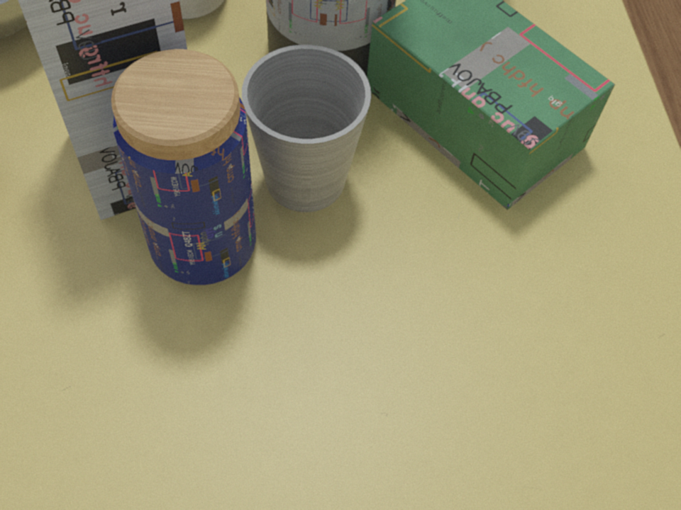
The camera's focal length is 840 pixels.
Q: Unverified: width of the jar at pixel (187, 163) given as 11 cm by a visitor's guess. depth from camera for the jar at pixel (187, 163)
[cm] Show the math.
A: Physical span ~ 6.4 cm
Edges: (129, 184), (248, 148)
Span in the image = sqrt((248 - 129)**2 + (184 - 148)**2) = 124 px
Depth = focal length * physical span / span in the image = 840 * 6.4 / 124 = 43.4 cm
